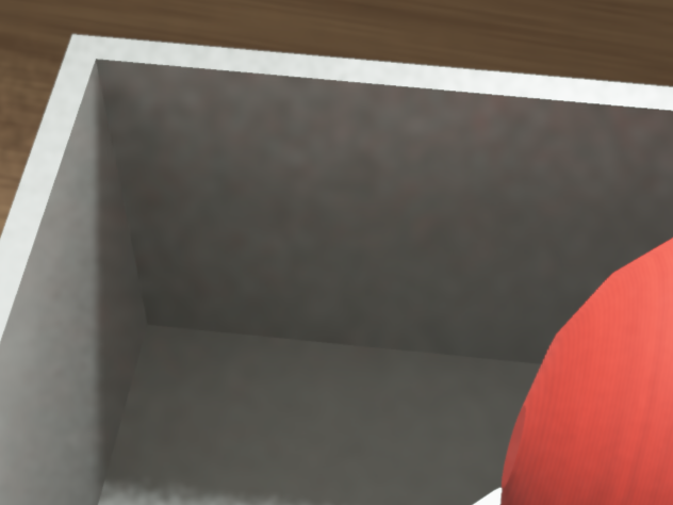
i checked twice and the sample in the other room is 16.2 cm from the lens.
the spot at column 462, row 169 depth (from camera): 30.1 cm
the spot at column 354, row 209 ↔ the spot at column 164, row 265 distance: 4.2 cm
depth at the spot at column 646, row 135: 28.8 cm
